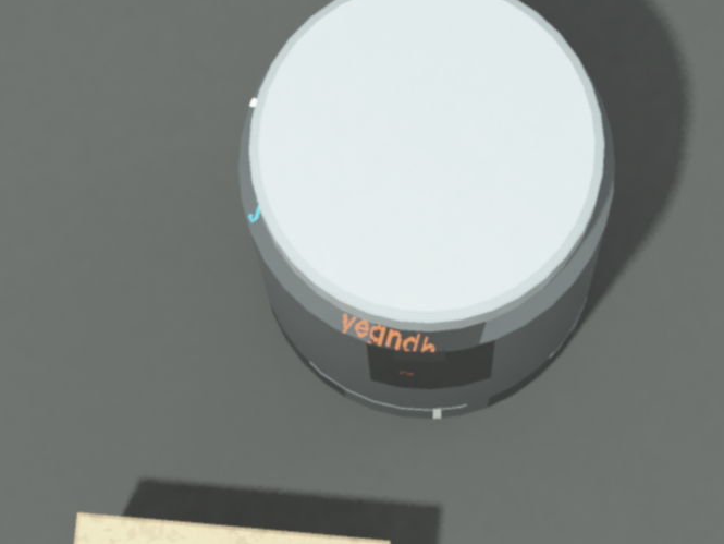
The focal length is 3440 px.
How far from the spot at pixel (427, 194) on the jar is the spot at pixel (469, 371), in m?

0.06

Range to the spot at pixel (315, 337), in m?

0.74

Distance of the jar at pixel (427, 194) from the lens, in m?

0.69

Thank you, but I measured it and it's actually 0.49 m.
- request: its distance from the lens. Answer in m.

0.49

